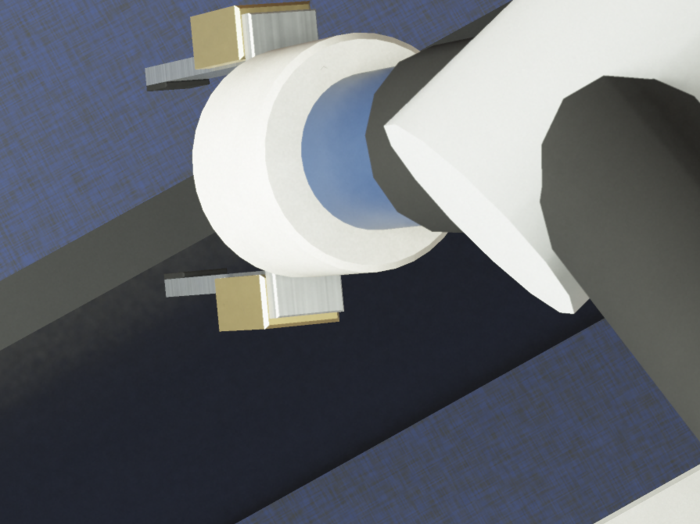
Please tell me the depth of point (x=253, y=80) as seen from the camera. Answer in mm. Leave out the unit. 1027
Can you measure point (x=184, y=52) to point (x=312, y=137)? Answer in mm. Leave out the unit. 1256
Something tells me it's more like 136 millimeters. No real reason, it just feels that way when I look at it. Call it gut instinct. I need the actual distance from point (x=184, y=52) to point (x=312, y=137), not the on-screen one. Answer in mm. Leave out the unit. 1256
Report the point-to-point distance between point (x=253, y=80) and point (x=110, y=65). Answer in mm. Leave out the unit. 1229
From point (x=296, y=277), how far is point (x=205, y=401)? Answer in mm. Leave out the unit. 558
